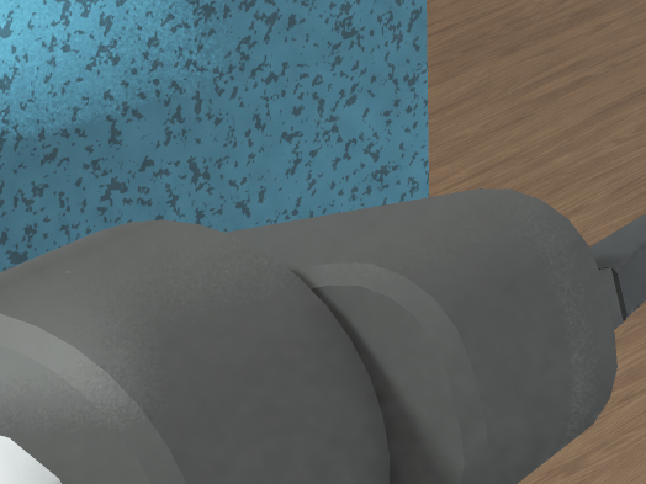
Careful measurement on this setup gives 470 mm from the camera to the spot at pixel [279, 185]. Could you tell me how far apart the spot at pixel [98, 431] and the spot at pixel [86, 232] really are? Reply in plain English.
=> I get 199 mm.
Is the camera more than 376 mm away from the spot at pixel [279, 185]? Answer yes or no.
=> Yes.
